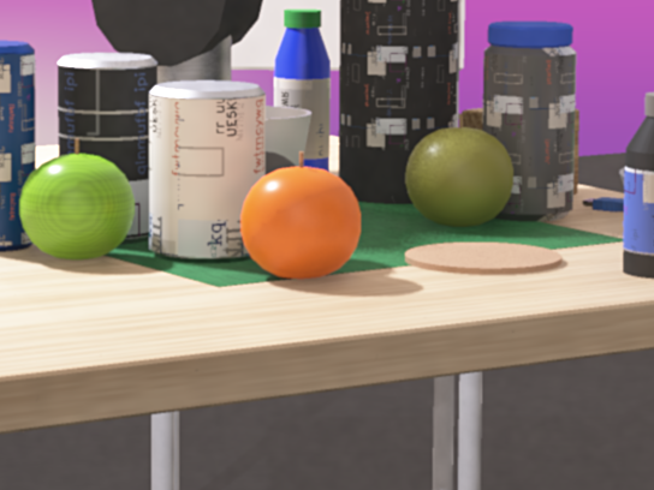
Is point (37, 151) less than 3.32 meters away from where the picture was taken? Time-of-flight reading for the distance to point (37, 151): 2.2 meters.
yes
